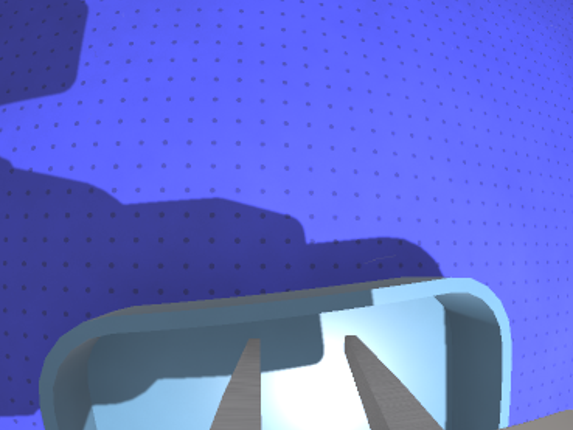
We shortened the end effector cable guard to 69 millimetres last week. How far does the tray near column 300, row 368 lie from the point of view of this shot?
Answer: The tray near column 300, row 368 is at a depth of 173 millimetres.
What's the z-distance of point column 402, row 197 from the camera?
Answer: Point column 402, row 197 has a depth from the camera of 201 millimetres.
